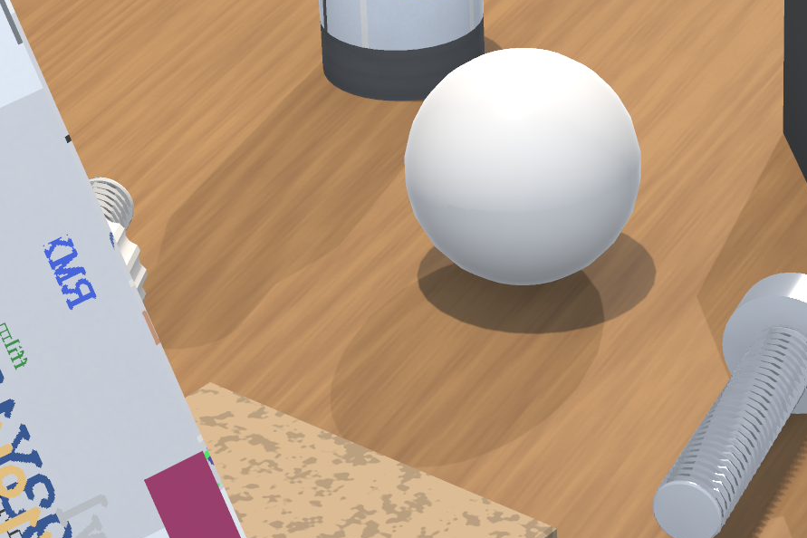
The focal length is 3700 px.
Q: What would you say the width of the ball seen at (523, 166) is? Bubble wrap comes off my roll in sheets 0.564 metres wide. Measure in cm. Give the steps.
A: Depth ≈ 87.6 cm
Edge pixels: (410, 200), (635, 132)
Size in pixels = sqrt((635 - 410)^2 + (200 - 132)^2) = 235 px
Physical size = depth * size in pixels / focal length = 87.6 * 235 / 3700 = 5.6 cm
